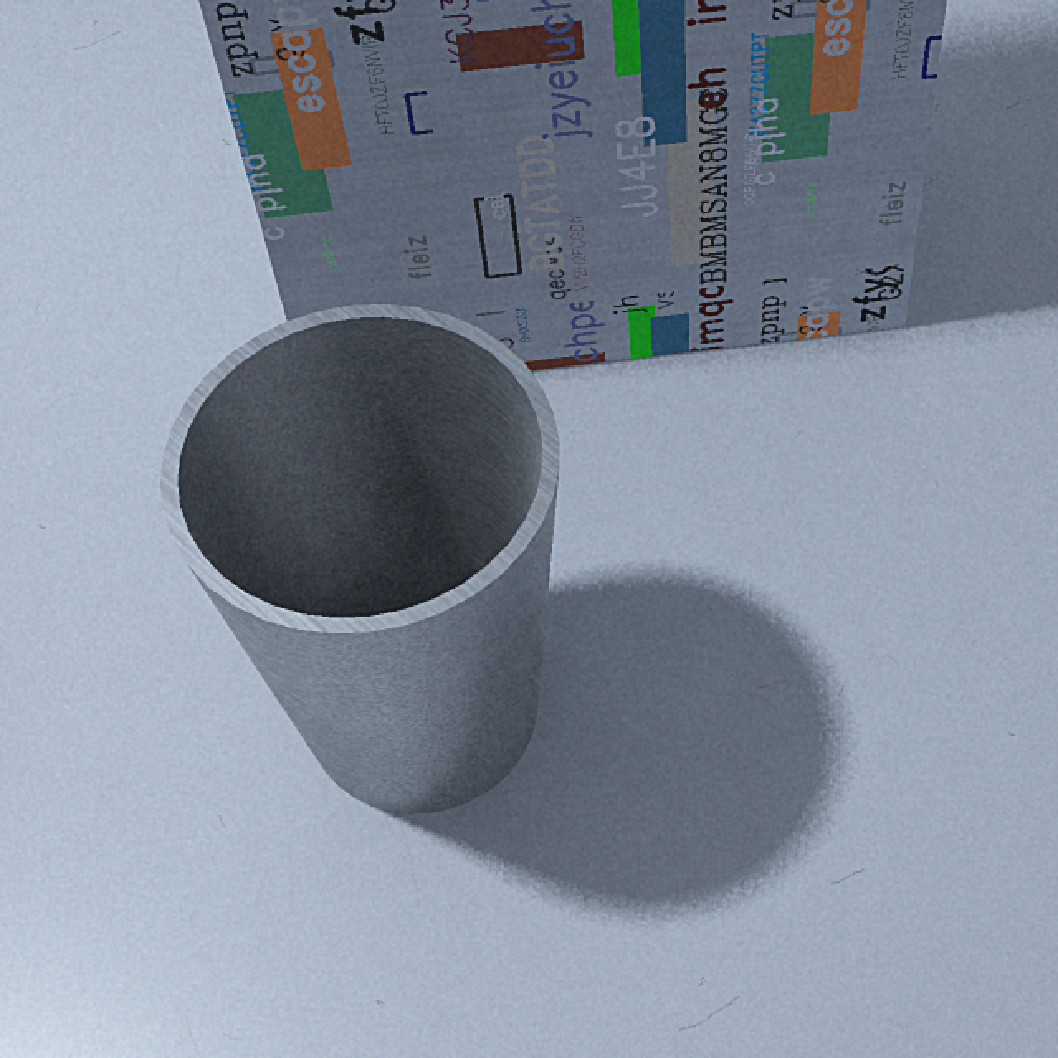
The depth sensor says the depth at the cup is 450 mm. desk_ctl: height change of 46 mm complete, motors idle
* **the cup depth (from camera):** 450 mm
